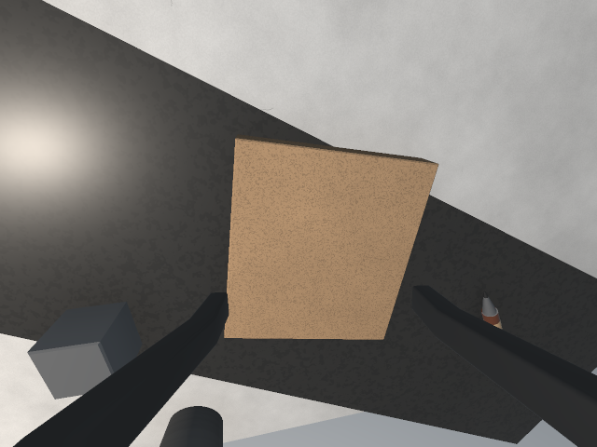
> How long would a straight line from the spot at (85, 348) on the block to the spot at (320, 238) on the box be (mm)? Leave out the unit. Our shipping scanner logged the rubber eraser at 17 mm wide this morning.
158
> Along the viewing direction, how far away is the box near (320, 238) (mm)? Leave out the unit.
187
